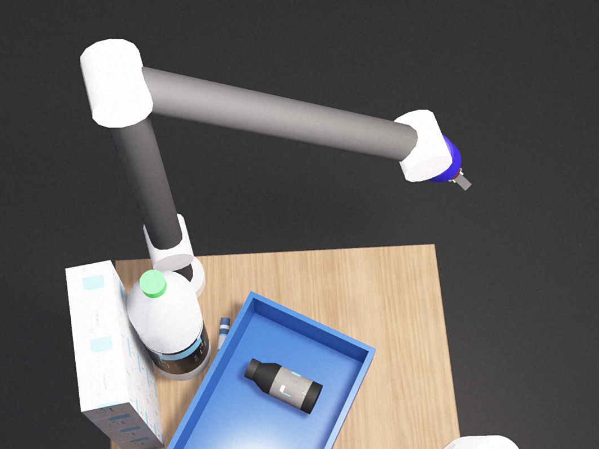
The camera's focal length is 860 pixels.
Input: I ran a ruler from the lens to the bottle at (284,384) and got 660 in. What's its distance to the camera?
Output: Roughly 48.5 in. The 660 in figure must have the wrong number or unit.
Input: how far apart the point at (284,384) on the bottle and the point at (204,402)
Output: 4.7 in.
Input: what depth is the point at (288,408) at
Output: 49.8 in.
